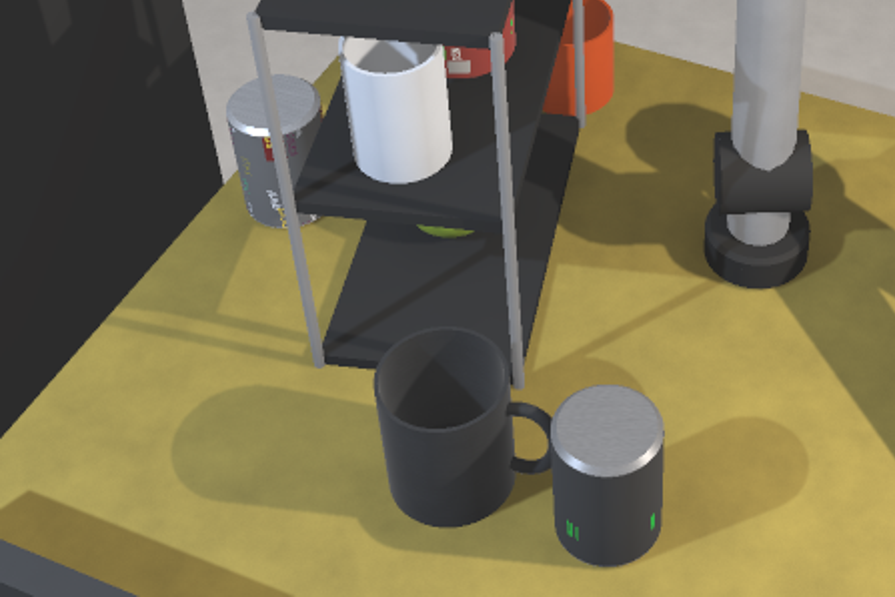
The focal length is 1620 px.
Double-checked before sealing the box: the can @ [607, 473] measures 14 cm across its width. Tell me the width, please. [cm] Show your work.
Real size = 14.0 cm (given)
No estimate is needed, so the answer is 14.0 cm.
